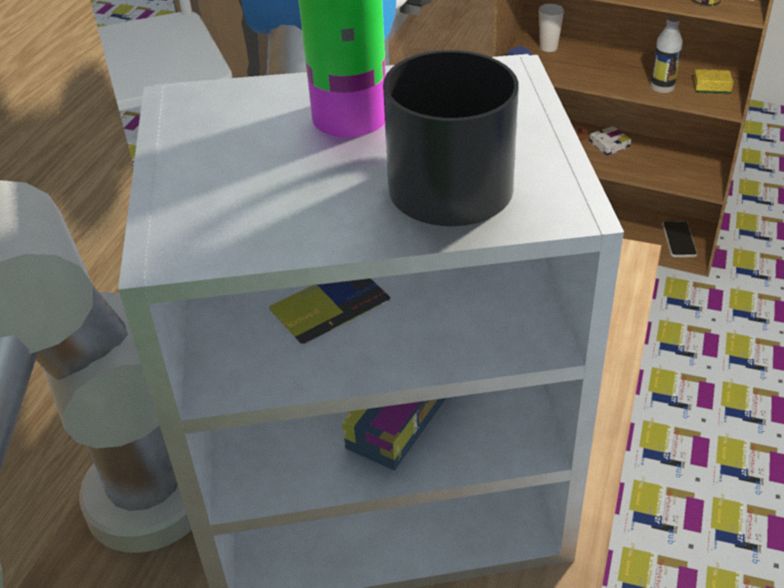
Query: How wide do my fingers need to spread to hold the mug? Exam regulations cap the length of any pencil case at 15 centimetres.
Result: Around 8.7 centimetres.
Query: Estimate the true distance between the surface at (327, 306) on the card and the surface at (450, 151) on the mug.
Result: Around 22.5 centimetres.
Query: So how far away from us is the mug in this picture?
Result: Around 62.5 centimetres.
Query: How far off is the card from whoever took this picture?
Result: Around 79 centimetres.
